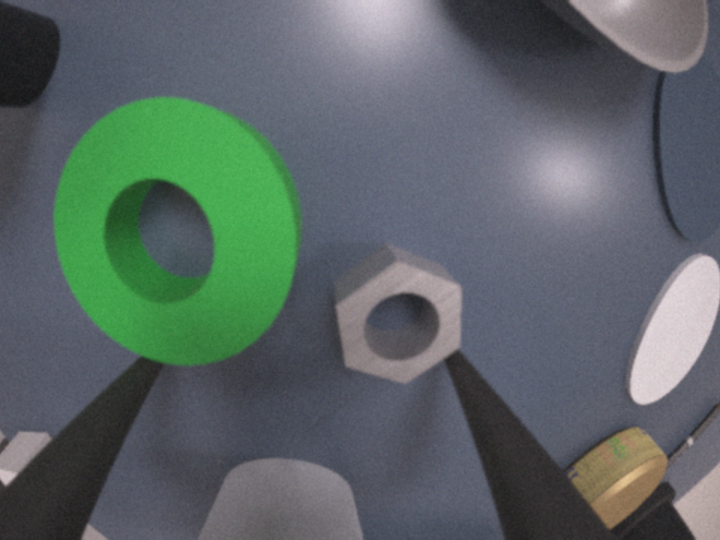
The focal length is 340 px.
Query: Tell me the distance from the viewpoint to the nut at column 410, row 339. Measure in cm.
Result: 9.9
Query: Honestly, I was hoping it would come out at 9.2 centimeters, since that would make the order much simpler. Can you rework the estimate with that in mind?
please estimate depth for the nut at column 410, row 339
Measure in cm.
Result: 9.9
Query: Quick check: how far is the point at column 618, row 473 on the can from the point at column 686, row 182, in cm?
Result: 14.4
